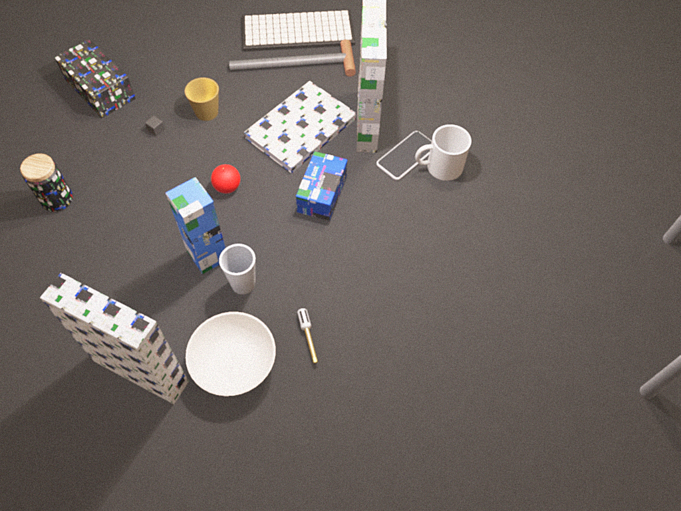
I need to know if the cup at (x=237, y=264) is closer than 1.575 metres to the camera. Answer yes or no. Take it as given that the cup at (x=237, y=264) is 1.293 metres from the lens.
Yes.
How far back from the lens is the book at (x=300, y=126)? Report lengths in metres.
1.501
